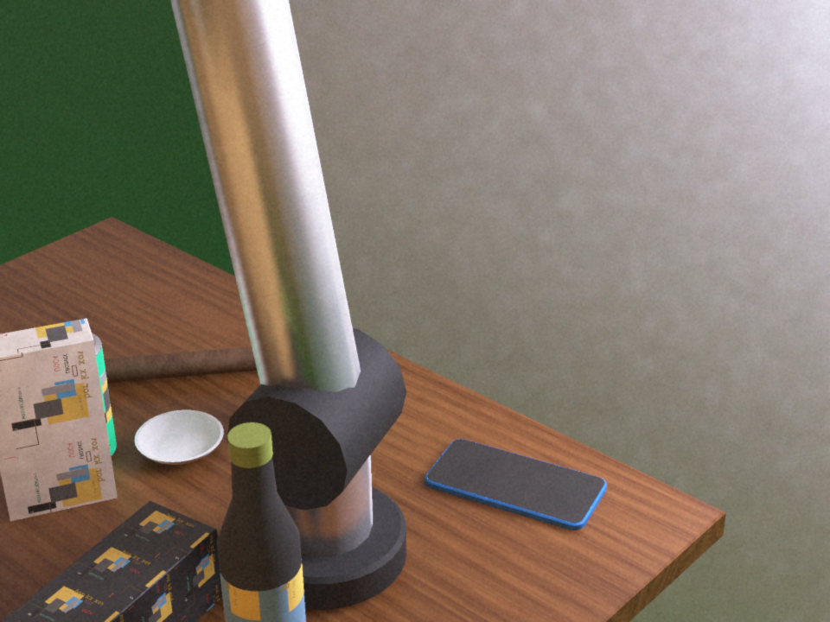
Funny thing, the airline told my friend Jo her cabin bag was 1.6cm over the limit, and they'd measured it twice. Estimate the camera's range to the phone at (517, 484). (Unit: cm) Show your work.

Actual size ≈ 15.6 cm
Opposite edges: (436, 461), (596, 506)
Size in pixels = √((596 − 436)² + (506 − 461)²) = 166 px
Focal length ≈ 1420 px
Distance = focal length × actual size ÷ size in pixels = 1420 × 15.6 ÷ 166 = 133.4 cm
